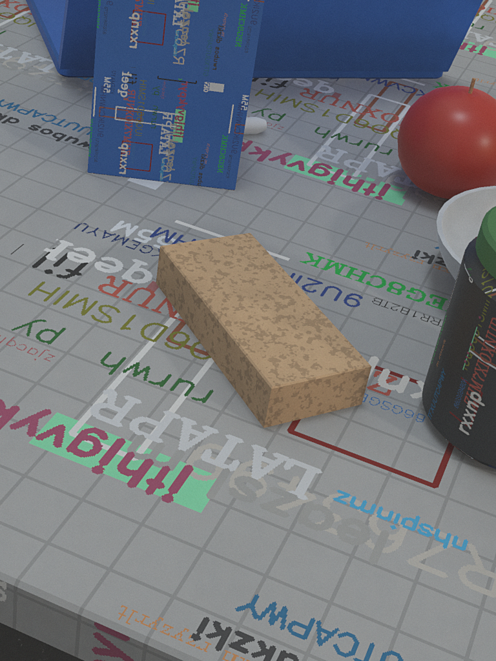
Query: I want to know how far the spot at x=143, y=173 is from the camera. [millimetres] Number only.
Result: 701
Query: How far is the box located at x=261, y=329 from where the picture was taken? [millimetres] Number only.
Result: 542
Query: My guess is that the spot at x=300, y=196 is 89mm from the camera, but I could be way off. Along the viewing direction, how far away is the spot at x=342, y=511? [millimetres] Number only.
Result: 483
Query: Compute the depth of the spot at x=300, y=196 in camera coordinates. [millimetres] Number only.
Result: 717
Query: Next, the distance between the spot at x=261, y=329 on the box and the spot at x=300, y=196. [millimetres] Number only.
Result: 198
